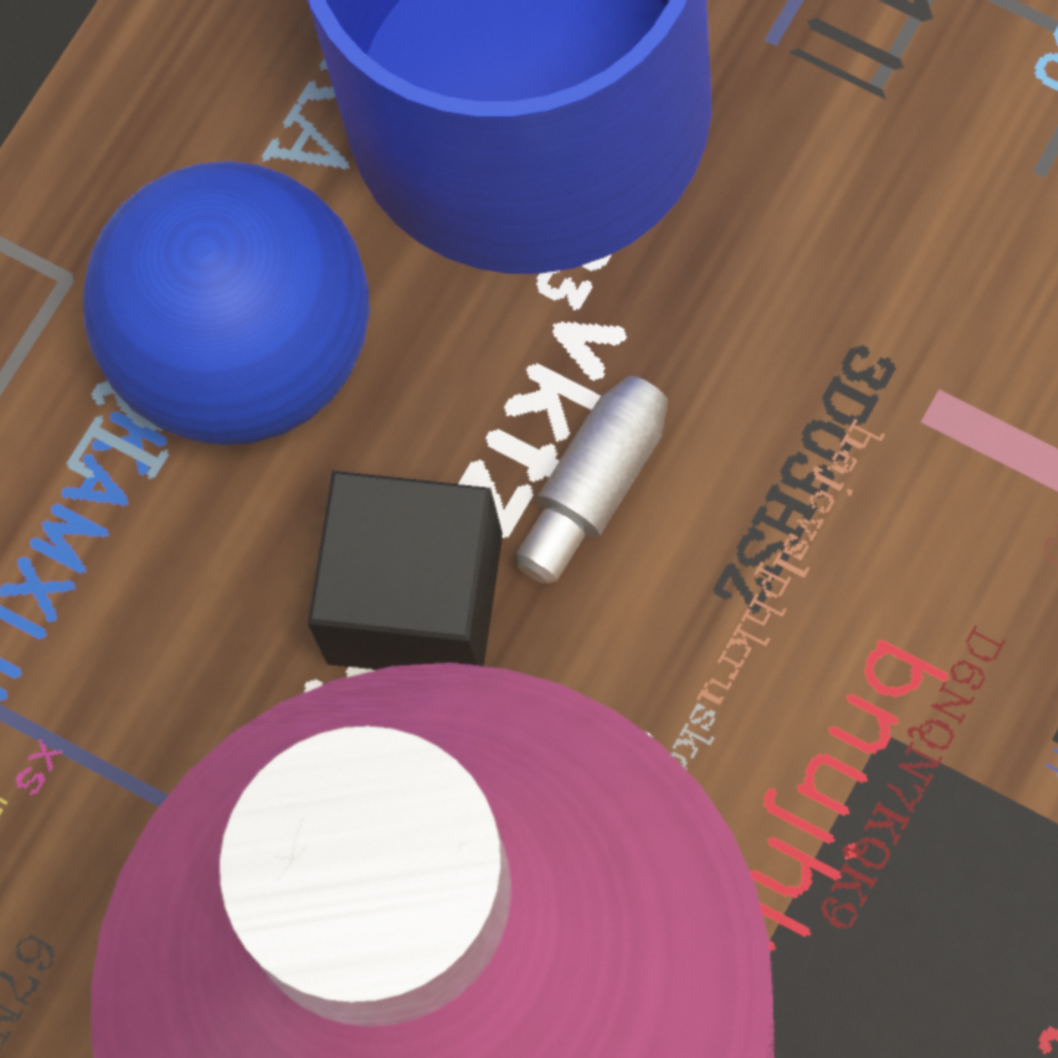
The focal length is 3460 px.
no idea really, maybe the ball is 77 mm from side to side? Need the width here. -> 55 mm.
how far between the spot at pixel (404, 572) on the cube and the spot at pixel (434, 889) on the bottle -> 307 mm.
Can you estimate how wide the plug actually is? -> 15 mm.
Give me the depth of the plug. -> 697 mm.
